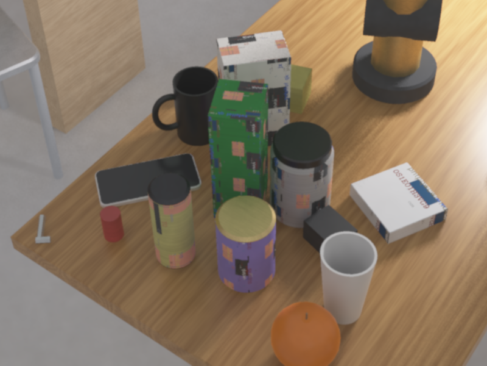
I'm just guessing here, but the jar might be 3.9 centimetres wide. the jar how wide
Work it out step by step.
Depth: about 113.5 cm
Edge pixels: (270, 174), (332, 175)
Span in the image = sqrt((332 - 270)^2 + (175 - 174)^2) = 62 px
Focal length: about 870 px
True span = depth * span in the image / focal length = 113.5 * 62 / 870 = 8.1 cm
